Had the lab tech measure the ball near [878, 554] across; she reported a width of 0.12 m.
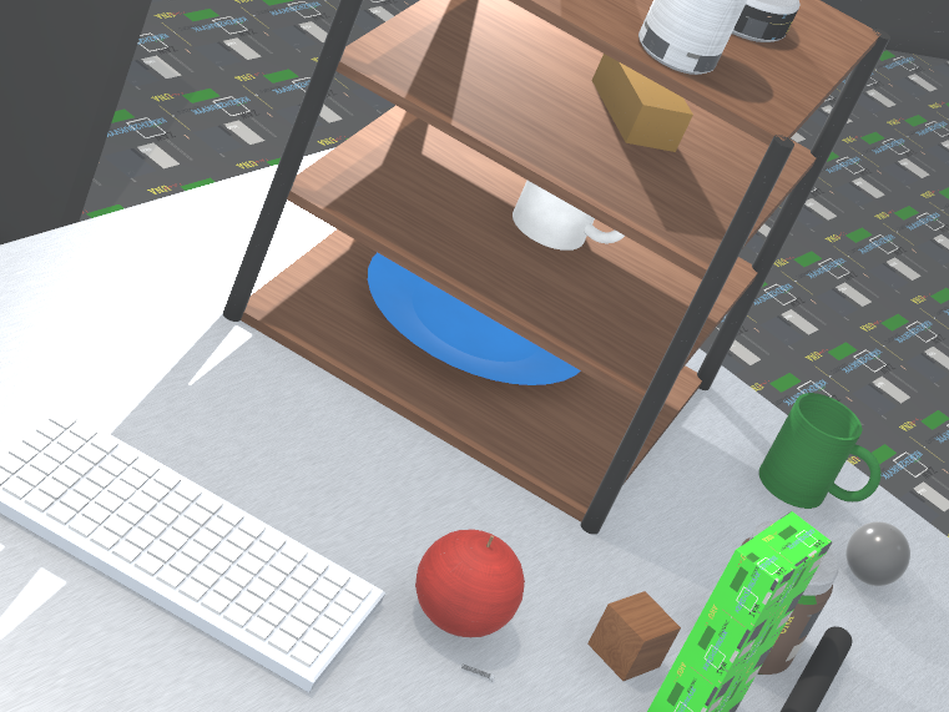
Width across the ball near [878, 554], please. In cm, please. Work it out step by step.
True size ≈ 12.0 cm (from the question)
No estimate is needed, so the answer is 12.0 cm.
